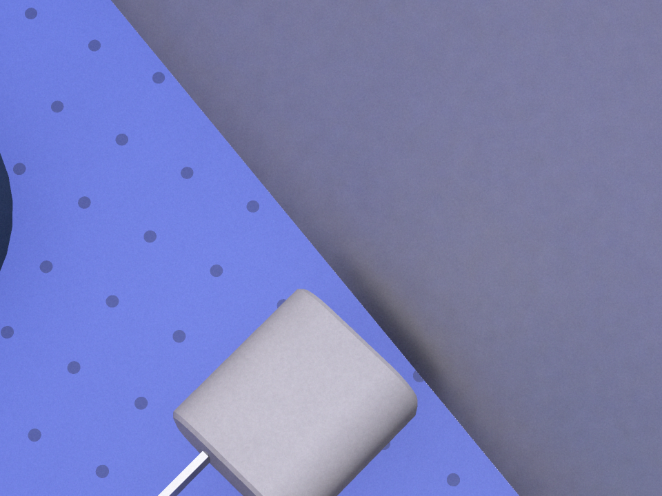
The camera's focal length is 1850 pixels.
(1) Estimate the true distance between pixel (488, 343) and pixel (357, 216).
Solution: 1.4 inches
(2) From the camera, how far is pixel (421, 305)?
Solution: 12.6 inches
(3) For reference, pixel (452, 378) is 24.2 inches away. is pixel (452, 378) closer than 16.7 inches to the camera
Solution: nope
